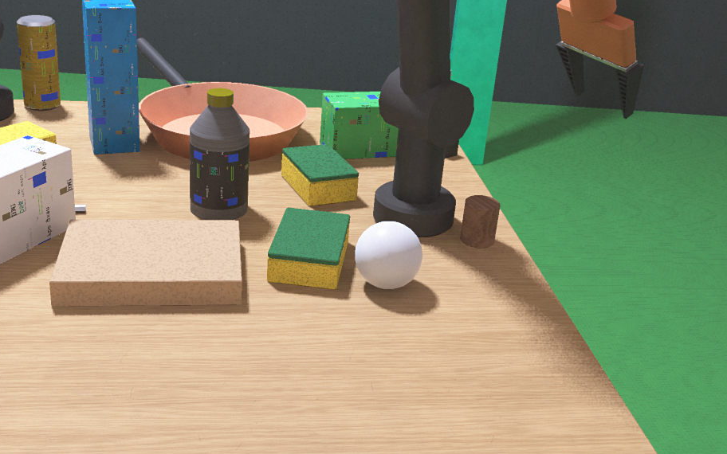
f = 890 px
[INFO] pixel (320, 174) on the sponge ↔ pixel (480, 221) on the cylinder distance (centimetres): 21
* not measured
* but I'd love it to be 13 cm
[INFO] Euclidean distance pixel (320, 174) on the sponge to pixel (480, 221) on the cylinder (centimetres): 21
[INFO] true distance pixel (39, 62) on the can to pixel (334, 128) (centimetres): 45
